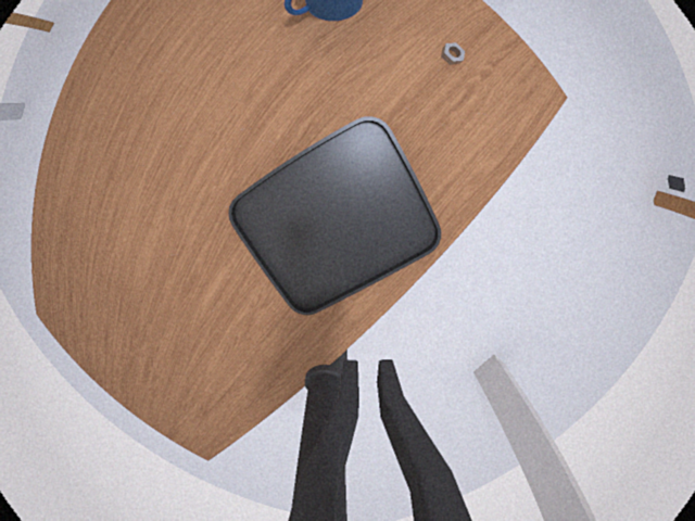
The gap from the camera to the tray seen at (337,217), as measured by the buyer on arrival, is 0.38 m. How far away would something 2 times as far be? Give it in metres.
0.76 m

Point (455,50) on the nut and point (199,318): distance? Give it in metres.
about 0.65 m

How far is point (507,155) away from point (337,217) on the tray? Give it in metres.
about 0.3 m

